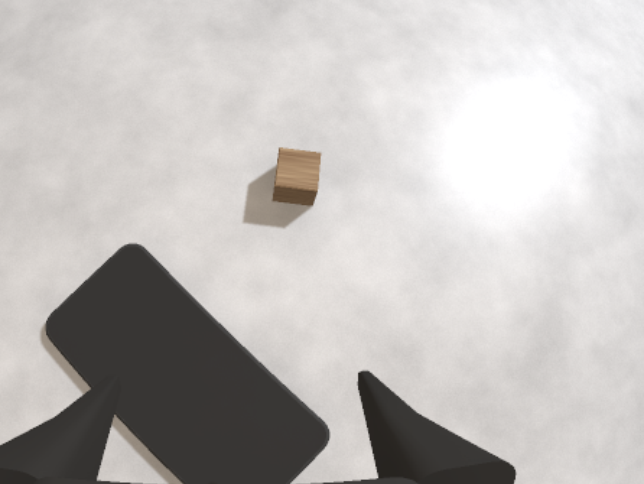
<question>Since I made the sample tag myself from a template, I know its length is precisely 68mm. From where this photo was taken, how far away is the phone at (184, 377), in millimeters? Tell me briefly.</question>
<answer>That's 245mm.</answer>
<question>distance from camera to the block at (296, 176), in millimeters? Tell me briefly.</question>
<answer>Depth: 269mm.</answer>
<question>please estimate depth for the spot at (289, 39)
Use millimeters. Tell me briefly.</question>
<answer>Somewhere near 322mm.</answer>
